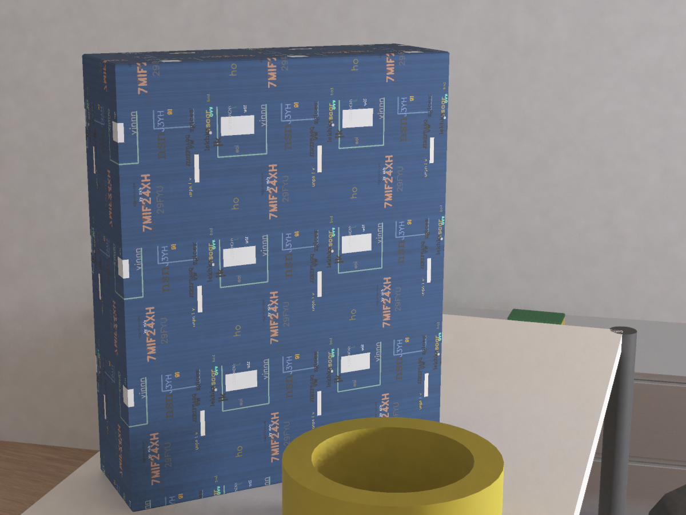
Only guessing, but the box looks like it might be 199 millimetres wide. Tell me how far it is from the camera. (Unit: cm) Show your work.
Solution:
True size ≈ 18.8 cm
Edges: (92, 283), (443, 271)
Size in pixels = √((443 − 92)² + (283 − 271)²) = 351 px
Focal length ≈ 1240 px
Distance from the camera = focal length × true size ÷ size in pixels = 1240 × 18.8 ÷ 351 = 66.4 cm
